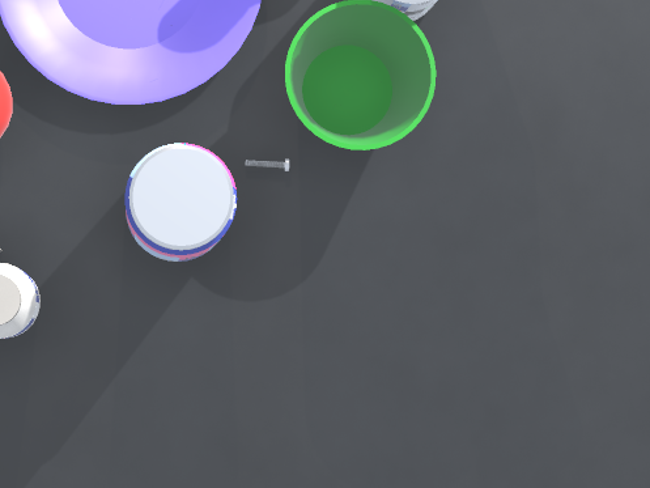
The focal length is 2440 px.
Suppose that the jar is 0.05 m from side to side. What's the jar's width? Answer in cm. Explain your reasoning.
True span = 5.0 cm (given)
There's nothing to calculate: the width is 5.0 cm.
